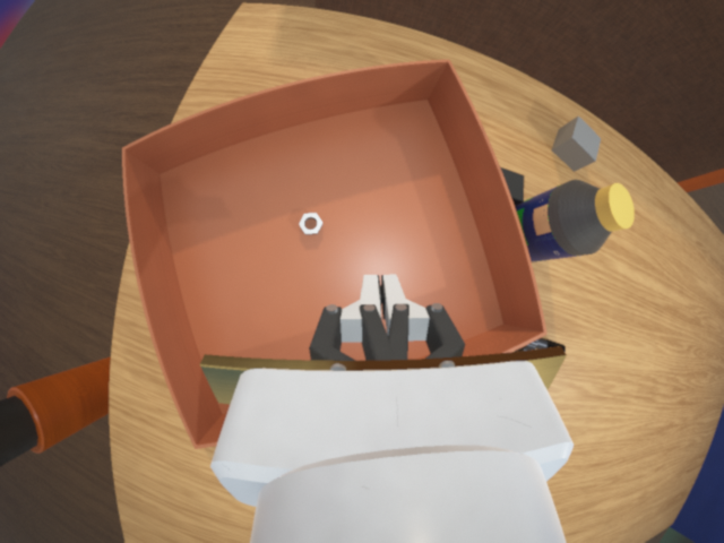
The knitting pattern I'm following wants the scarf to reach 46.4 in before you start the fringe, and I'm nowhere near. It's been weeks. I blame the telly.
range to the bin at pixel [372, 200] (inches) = 9.9
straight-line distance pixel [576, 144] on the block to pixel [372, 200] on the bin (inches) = 8.8
